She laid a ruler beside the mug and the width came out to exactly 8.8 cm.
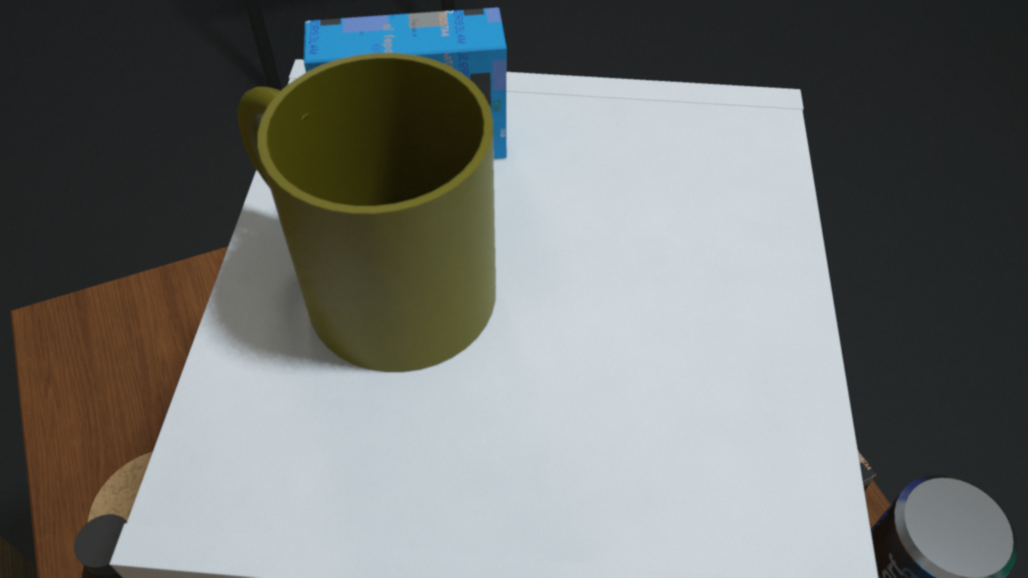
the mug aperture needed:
8.8 cm
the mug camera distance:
41.9 cm
